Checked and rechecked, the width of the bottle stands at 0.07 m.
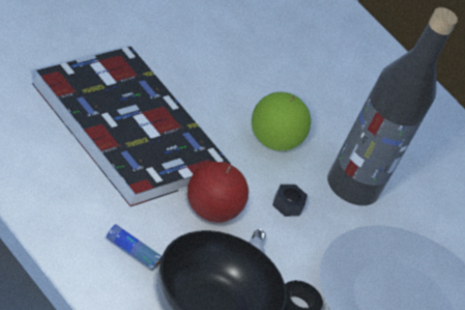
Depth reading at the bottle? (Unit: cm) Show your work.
Real size = 7.0 cm (from the question)
Opposite edges: (370, 91), (423, 118)
Size in the image = sqrt((423 - 370)**2 + (118 - 91)**2) = 59 px
Focal length ~ 1590 px
Depth = focal length * real size / size in the image = 1590 * 7.0 / 59 = 188.6 cm
